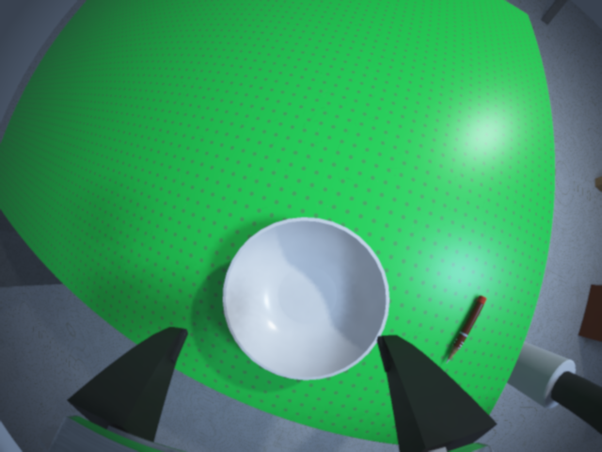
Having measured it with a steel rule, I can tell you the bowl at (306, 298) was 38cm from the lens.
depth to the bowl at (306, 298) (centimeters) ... 38
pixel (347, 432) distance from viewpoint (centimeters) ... 35
